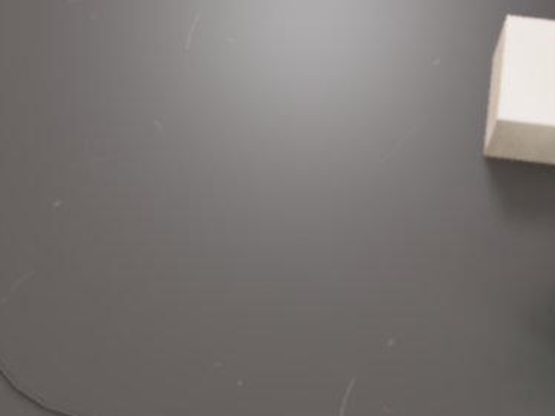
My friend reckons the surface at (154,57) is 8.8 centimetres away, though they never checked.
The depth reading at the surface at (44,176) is 105.4 centimetres.
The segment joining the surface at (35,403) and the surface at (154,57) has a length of 21.1 centimetres.
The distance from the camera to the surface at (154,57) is 107.6 centimetres.
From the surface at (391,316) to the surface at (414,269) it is 3 centimetres.
